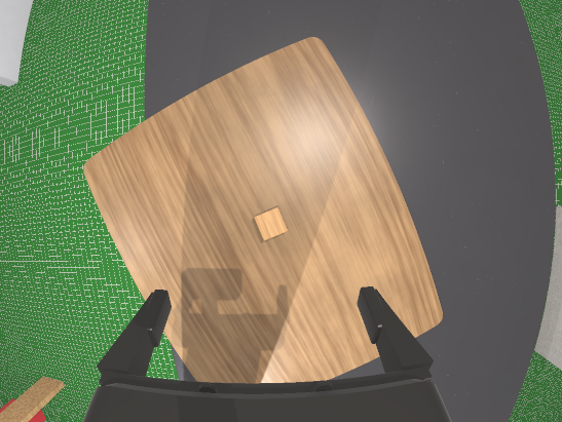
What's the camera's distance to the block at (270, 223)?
approximately 0.34 metres
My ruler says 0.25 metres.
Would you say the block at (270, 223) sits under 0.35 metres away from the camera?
yes
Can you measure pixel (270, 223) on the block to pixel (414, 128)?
approximately 0.17 metres
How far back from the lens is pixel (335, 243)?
approximately 0.27 metres
